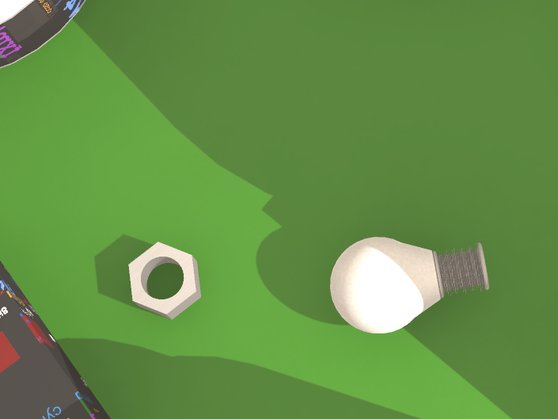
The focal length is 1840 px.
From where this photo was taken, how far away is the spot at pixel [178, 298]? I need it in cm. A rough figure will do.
46 cm.

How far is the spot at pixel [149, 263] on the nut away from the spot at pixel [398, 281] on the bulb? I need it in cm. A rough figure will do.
7 cm.

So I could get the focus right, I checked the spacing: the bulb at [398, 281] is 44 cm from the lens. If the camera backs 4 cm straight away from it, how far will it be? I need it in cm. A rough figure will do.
48 cm.

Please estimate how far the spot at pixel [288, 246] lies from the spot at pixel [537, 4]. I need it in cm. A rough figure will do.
9 cm.

